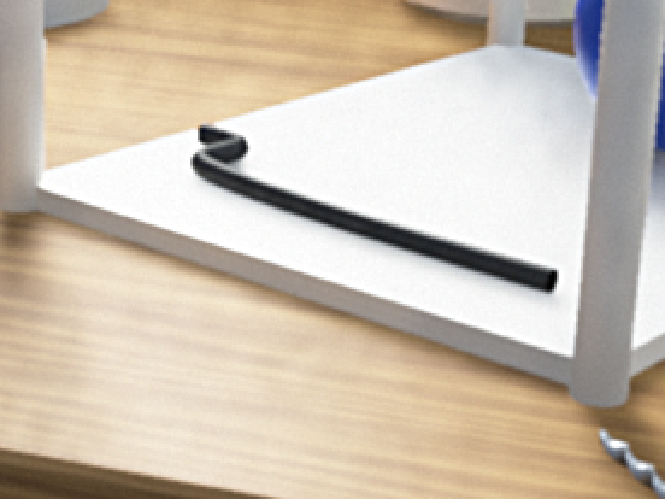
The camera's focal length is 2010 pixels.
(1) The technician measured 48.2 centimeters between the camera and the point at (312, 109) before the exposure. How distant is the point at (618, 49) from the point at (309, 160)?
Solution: It comes to 13.6 centimeters.
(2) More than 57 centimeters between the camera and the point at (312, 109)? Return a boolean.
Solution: False
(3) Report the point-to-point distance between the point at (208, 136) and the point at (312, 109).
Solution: 4.3 centimeters
